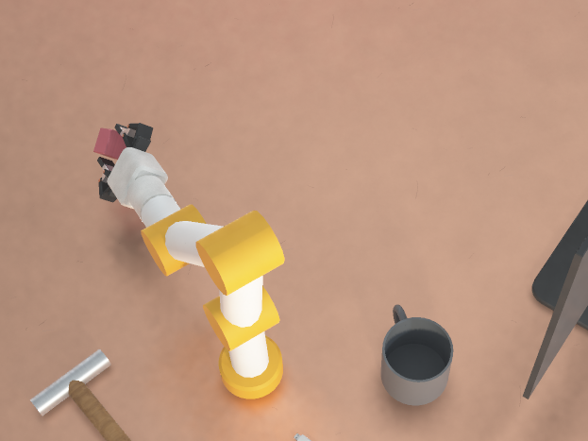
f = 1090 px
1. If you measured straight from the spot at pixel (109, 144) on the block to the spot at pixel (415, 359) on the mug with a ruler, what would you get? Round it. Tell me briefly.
That's roughly 0.5 metres.
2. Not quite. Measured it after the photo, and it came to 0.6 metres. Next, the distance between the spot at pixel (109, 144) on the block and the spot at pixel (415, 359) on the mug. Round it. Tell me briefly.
0.6 metres, as you mentioned.
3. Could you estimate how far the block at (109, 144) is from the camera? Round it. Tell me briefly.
1.8 metres.
